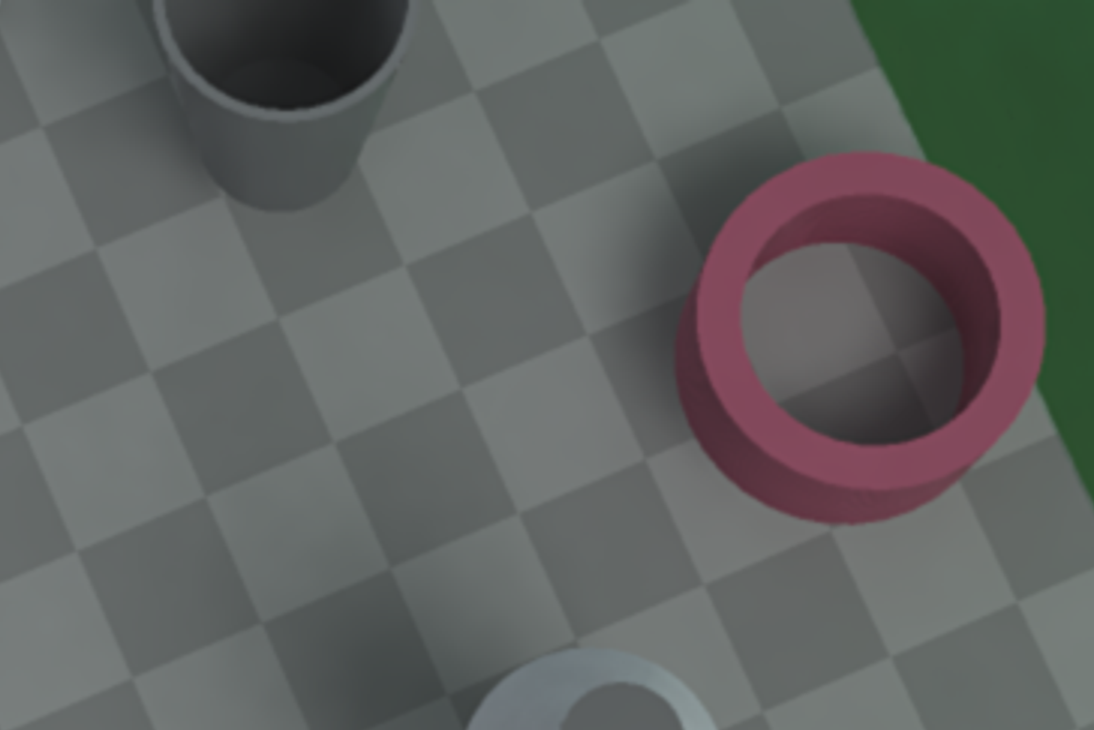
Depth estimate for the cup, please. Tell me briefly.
The depth is 0.996 m.
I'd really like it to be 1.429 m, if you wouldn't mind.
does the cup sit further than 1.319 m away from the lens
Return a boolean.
False
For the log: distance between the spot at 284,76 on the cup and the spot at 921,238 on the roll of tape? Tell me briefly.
About 0.2 m.
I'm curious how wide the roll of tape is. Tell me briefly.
0.11 m wide.
